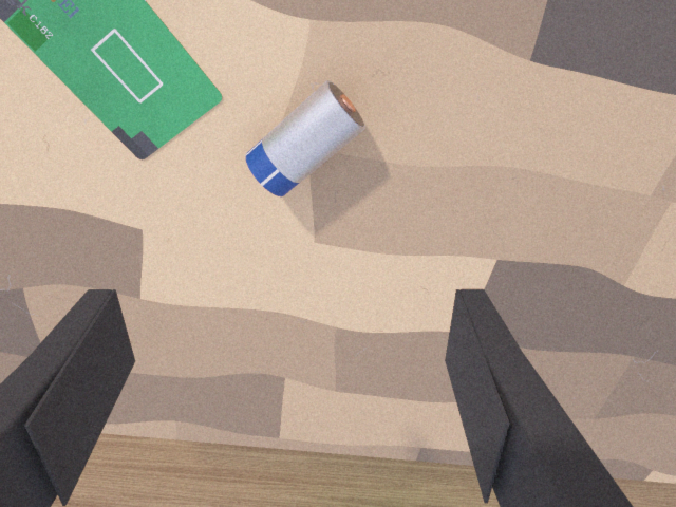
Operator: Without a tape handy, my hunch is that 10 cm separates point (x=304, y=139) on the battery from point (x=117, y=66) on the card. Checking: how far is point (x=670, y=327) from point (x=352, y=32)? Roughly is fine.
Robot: Approx. 26 cm
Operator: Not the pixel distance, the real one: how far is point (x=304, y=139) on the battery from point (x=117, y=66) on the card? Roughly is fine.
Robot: Approx. 9 cm
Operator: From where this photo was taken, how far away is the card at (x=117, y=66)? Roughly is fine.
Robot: Approx. 22 cm
